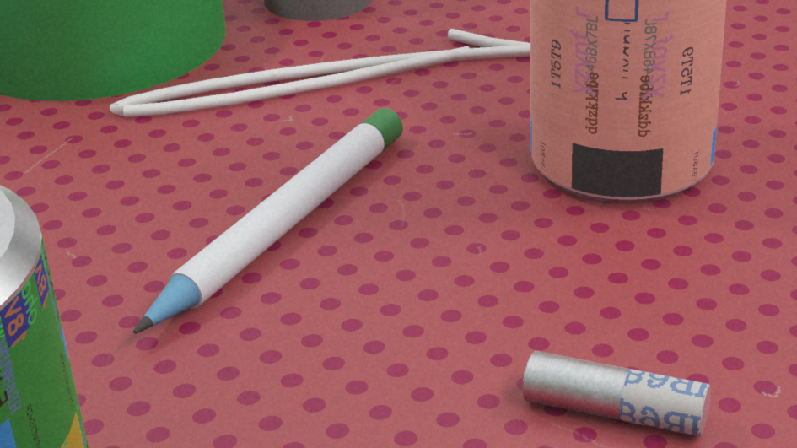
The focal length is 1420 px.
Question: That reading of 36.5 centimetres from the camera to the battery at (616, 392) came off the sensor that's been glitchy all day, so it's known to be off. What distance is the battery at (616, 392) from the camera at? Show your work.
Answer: Real size ≈ 5.1 cm
Endpoints: (524, 374), (708, 410)
Size in the image = √((708 − 524)² + (410 − 374)²) = 187 px
Distance = focal length × real size / size in the image = 1420 × 5.1 / 187 = 38.7 cm
